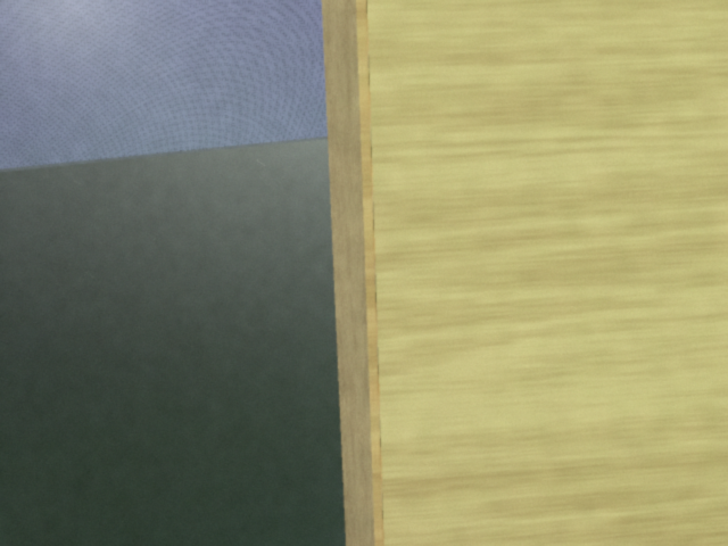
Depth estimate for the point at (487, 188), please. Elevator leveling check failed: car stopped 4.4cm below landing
About 37.2cm.
